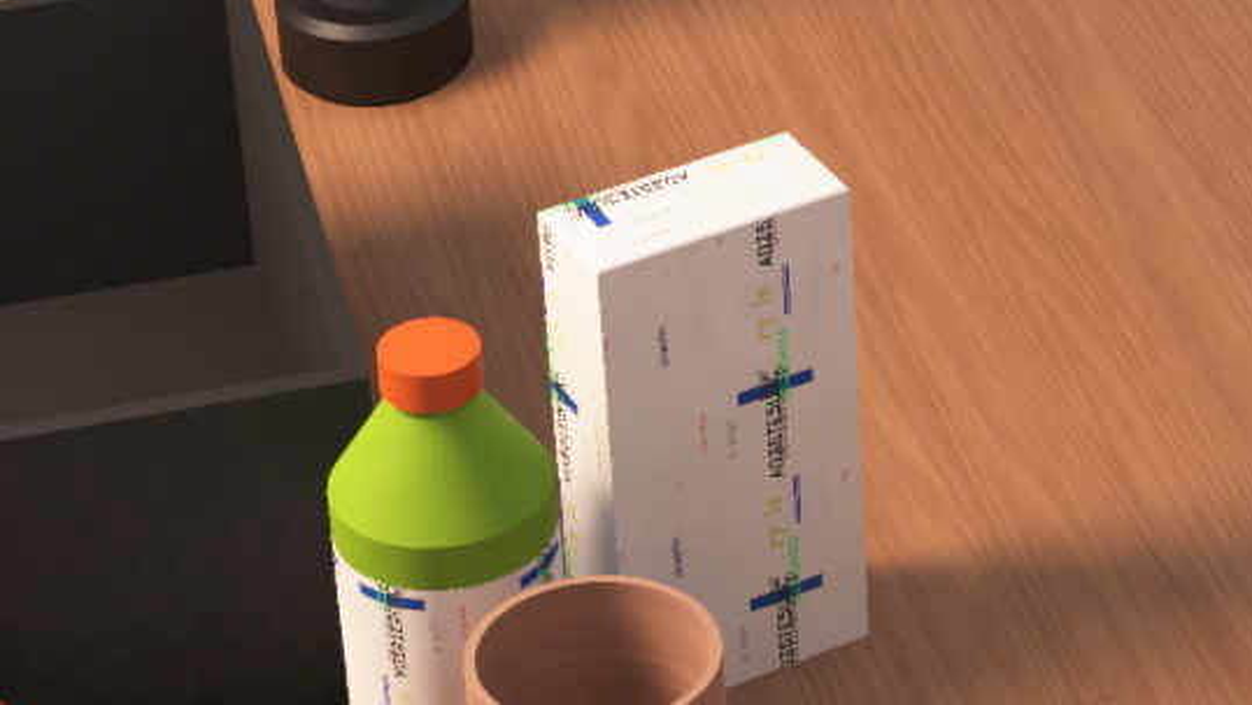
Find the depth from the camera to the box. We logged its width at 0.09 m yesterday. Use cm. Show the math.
Actual span = 9.0 cm (from the question)
Edge pixels: (554, 426), (856, 402)
Span in the image = √((856 − 554)² + (426 − 402)²) = 303 px
Focal length ≈ 5140 px
Depth = focal length × actual span ÷ span in the image = 5140 × 9.0 ÷ 303 = 152.7 cm
